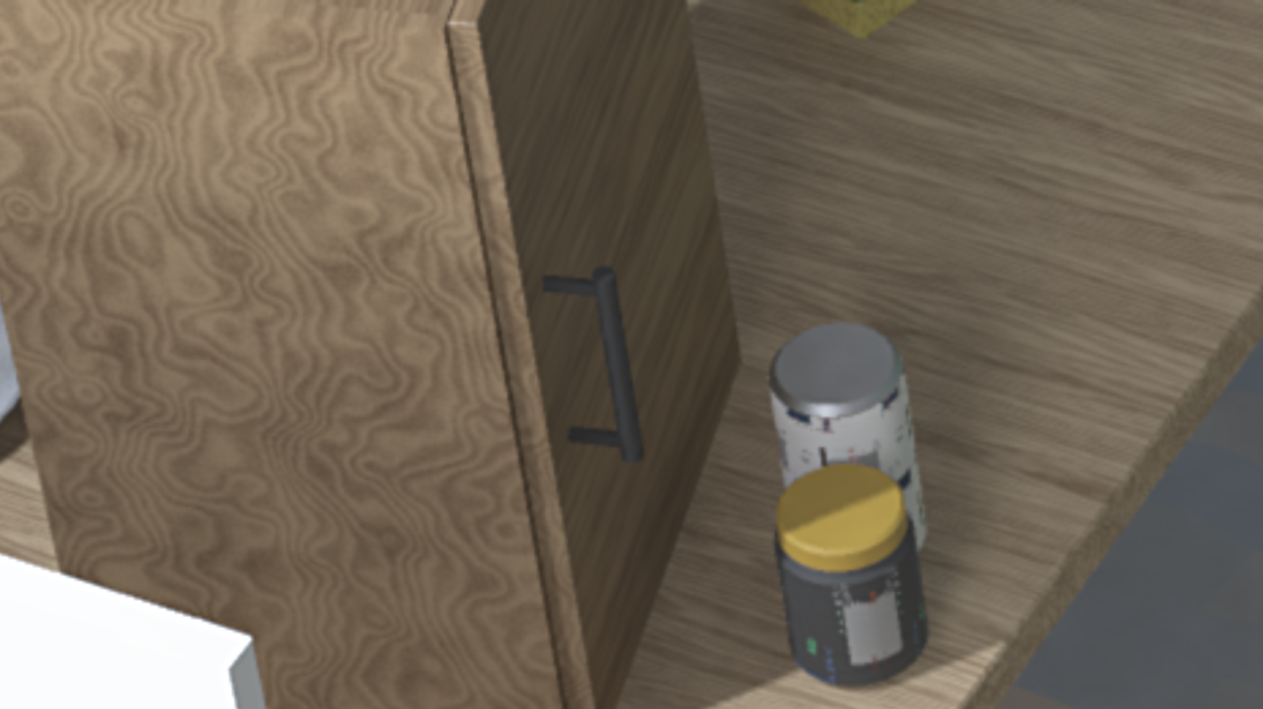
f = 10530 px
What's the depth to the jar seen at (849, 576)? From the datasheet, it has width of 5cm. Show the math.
Actual size ≈ 5.0 cm (given)
Endpoints: (782, 584), (917, 565)
Apparent size = sqrt((917 - 782)^2 + (584 - 565)^2) = 136 px
Depth = focal length * actual size / apparent size = 10530 * 5.0 / 136 = 387.1 cm
